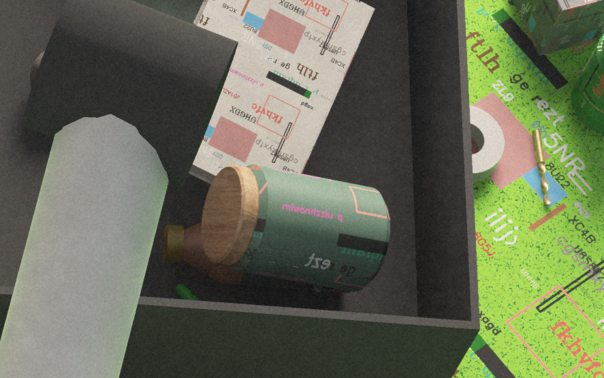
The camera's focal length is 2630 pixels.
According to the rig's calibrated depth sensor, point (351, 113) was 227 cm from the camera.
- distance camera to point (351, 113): 227 cm
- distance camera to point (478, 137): 228 cm
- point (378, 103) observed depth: 228 cm
